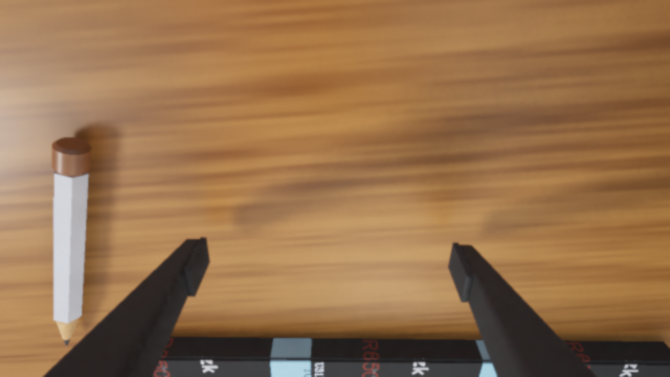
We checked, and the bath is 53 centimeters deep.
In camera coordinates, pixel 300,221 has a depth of 13.1 centimeters.
